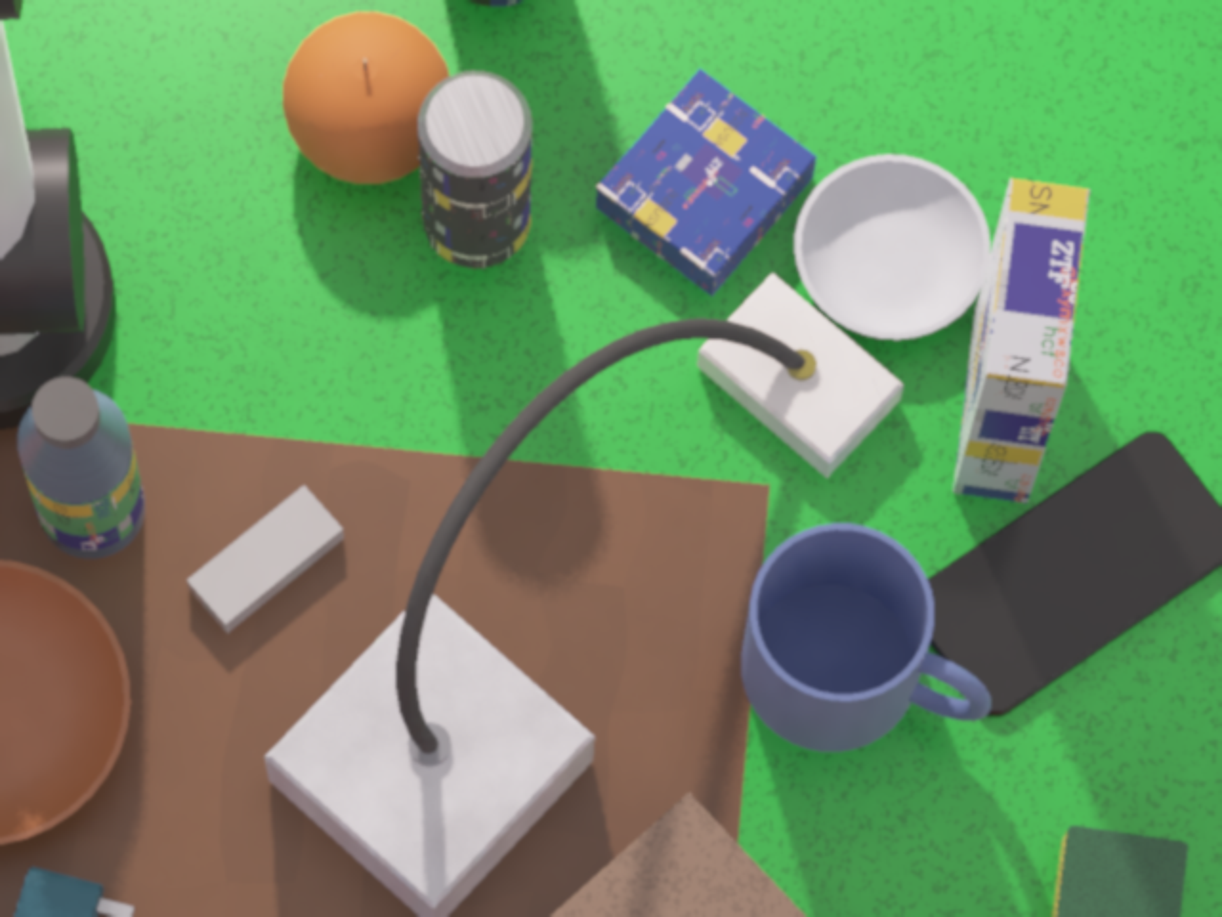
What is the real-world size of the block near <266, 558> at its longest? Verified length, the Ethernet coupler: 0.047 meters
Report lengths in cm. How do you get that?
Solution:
Distance ~ 241.7 cm
Edges: (206, 607), (325, 510)
Size in pixels = sqrt((325 - 206)**2 + (607 - 510)**2) = 154 px
Focal length ~ 5070 px
Real size = distance * size in pixels / focal length = 241.7 * 154 / 5070 = 7.3 cm
